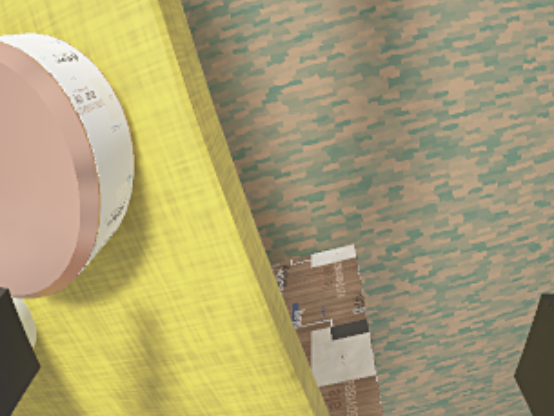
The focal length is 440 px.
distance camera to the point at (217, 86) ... 0.808 m
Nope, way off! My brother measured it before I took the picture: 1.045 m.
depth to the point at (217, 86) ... 1.045 m
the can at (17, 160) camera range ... 0.138 m
